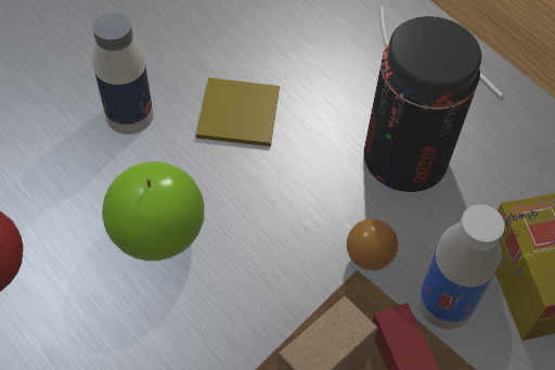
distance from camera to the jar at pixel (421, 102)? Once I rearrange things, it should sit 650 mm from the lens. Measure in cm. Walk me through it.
Physical span ≈ 7.5 cm
Endpoints: (376, 88), (464, 119)
Apparent span = √((464 - 376)² + (119 - 88)²) = 93 px
Focal length ≈ 800 px
Distance = focal length × physical span / apparent span = 800 × 7.5 / 93 = 64.5 cm
